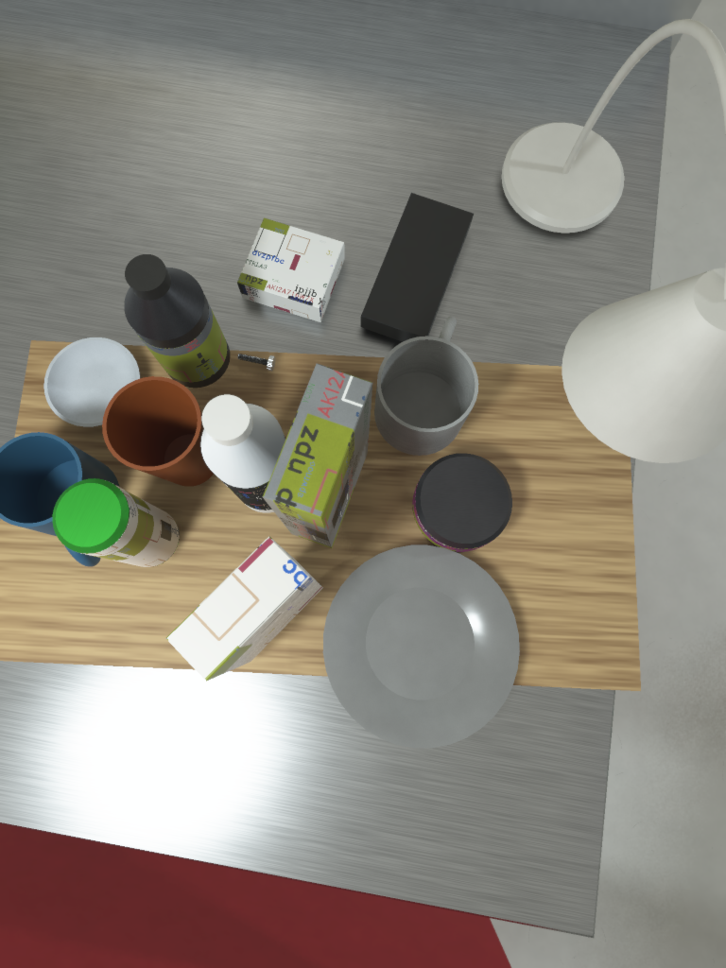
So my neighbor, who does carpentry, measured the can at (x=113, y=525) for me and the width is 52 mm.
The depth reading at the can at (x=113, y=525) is 421 mm.
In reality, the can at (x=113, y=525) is 52 mm wide.
